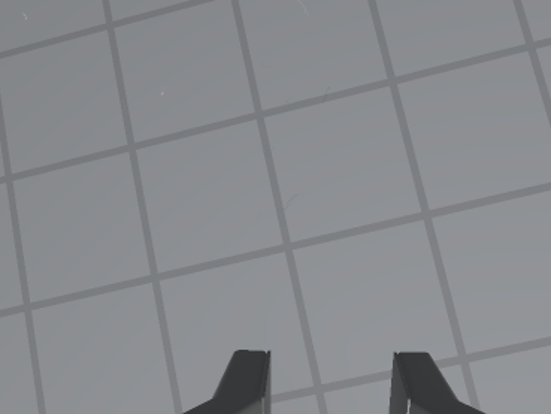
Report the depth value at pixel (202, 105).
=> 18.7 centimeters or so.
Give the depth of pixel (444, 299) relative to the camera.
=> Maybe 16.2 centimeters.
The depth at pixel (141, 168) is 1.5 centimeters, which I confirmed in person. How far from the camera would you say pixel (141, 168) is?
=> I think there's been a mix-up: it looks like 18.8 centimeters, not 1.5 centimeters.
